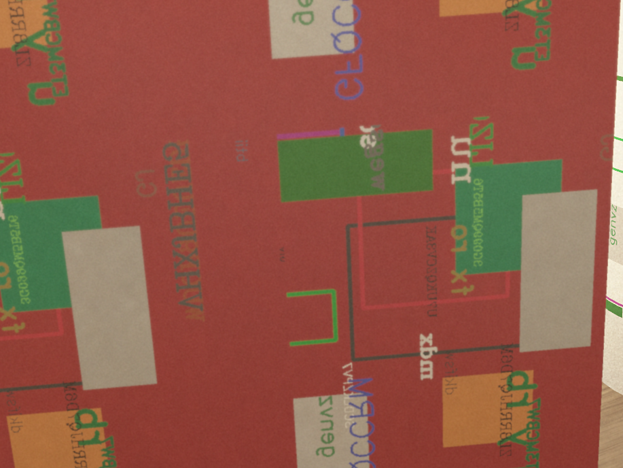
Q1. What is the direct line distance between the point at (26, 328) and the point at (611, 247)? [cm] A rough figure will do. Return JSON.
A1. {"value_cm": 29}

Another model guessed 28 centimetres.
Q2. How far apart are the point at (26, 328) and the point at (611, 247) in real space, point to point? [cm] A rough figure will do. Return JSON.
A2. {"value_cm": 29}

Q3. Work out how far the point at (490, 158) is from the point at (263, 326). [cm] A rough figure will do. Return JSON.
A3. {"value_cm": 8}

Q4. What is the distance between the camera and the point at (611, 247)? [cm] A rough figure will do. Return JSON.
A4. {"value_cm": 44}

